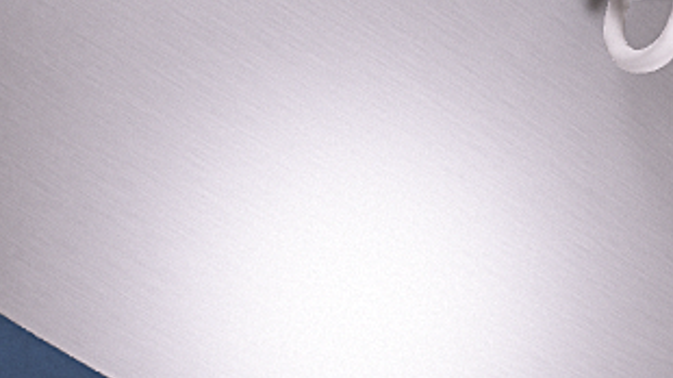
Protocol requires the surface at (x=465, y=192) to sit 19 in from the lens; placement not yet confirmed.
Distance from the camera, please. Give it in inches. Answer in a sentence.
The surface at (x=465, y=192) sits 14 in from the camera.

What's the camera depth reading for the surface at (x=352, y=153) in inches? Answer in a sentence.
The camera sees the surface at (x=352, y=153) at a depth of 13.8 in.

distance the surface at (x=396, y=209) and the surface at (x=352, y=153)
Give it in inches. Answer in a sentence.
As the crow flies, the surface at (x=396, y=209) to the surface at (x=352, y=153) is 1.4 in.

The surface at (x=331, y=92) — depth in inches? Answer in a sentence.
The camera sees the surface at (x=331, y=92) at a depth of 13.6 in.

